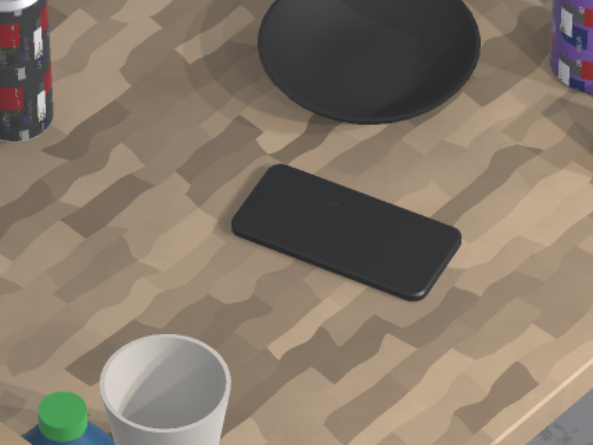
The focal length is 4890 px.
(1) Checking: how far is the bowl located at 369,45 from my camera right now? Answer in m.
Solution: 3.4
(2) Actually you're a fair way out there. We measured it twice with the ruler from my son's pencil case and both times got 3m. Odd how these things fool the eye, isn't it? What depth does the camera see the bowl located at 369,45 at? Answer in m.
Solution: 3
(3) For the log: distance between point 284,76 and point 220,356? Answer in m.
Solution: 0.3
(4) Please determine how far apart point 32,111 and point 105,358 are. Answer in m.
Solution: 0.2
